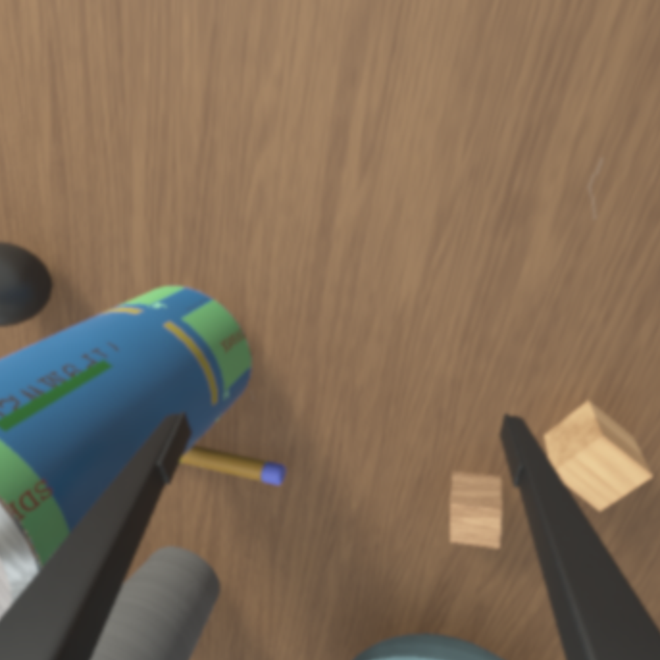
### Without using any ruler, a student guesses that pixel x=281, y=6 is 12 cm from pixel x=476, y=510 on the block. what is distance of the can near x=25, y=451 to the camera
12.5 cm.

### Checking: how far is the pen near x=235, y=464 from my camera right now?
24.3 cm.

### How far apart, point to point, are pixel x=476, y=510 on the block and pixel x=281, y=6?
21.1 cm.

